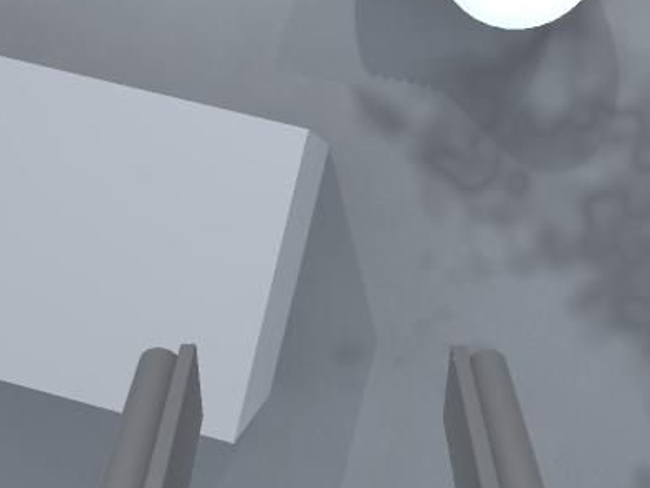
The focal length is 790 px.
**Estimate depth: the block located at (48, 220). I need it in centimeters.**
~12.1cm

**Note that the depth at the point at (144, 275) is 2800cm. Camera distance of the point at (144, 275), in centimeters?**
That 2800cm doesn't fit this picture. I'd estimate 12cm.

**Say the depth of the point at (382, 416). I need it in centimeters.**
~14.8cm

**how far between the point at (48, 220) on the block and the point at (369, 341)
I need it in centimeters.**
~6.1cm

